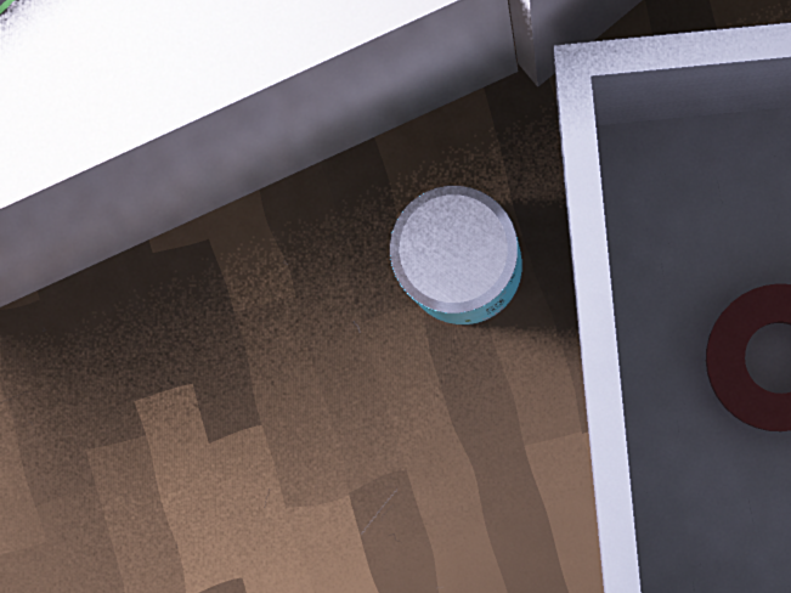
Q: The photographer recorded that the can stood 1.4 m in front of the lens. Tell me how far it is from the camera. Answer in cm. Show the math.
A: Depth = 140.0 cm, as given
So the depth is 140.0 cm.
